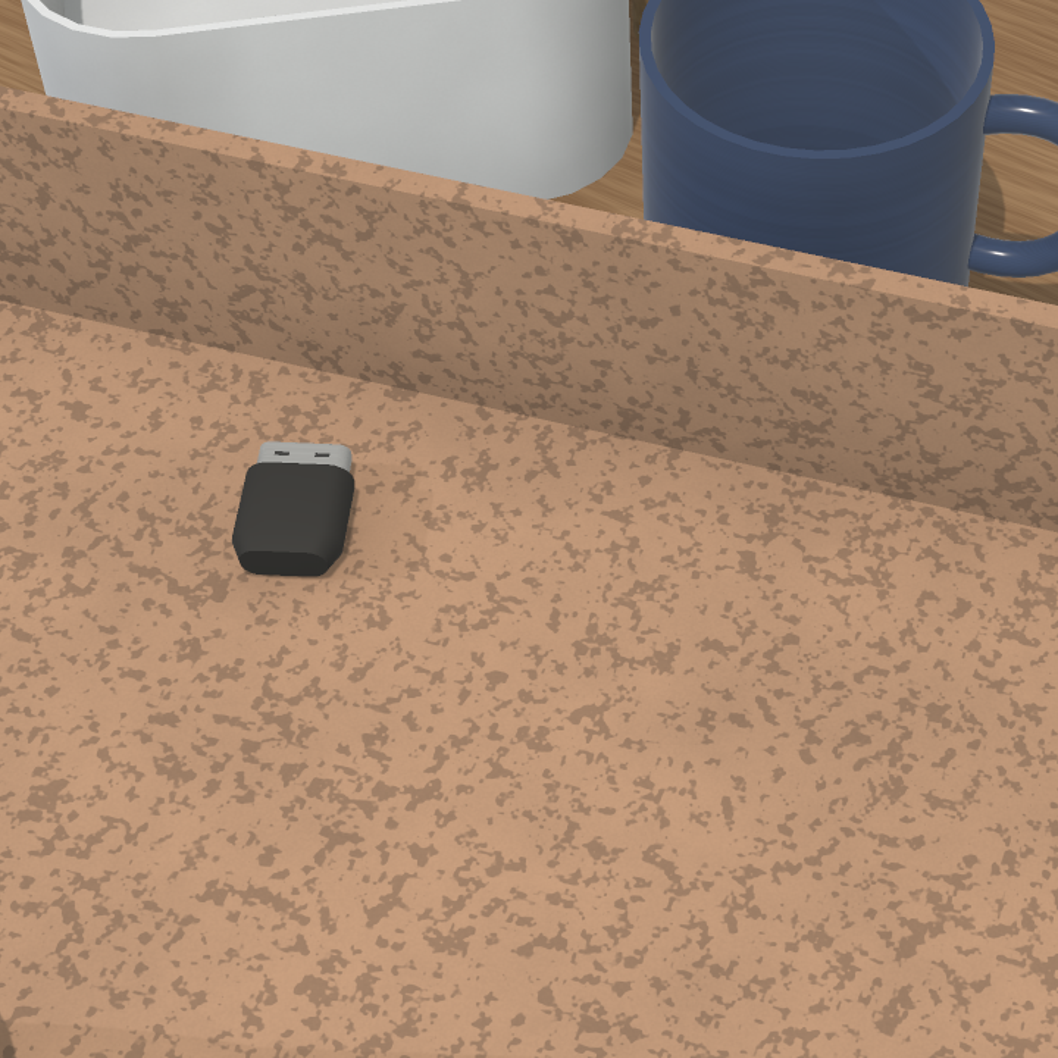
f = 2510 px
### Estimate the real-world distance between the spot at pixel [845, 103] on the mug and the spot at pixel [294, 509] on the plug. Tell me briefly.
7.7 inches

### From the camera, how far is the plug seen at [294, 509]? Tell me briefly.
About 24.3 inches from the camera.

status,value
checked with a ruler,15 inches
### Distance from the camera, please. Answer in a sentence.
It's 15 inches away.

